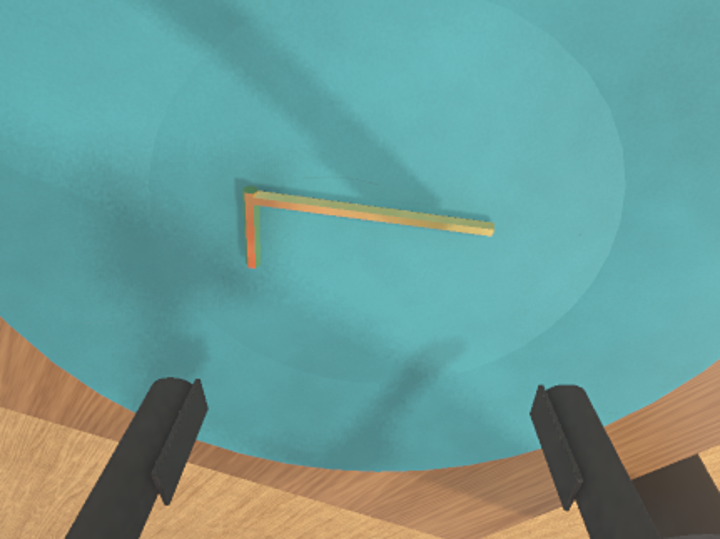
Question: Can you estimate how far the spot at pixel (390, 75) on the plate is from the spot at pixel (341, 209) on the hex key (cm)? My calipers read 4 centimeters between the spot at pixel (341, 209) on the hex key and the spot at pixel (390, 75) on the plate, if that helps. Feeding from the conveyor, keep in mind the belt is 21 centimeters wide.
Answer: 4

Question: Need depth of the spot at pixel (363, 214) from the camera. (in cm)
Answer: 13.7

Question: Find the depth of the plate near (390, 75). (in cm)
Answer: 11.5

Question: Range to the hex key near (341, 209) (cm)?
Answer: 13.6

